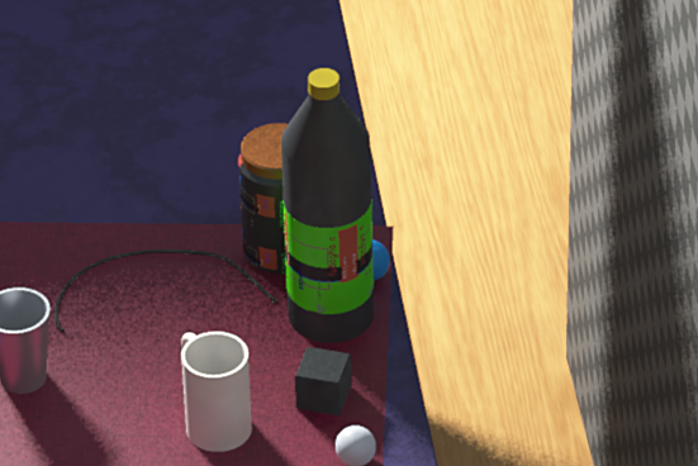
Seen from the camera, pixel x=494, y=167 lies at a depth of 5.37 meters.
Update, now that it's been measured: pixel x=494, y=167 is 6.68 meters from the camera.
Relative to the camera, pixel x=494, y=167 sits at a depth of 6.68 meters.
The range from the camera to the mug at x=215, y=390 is 4.88 meters.
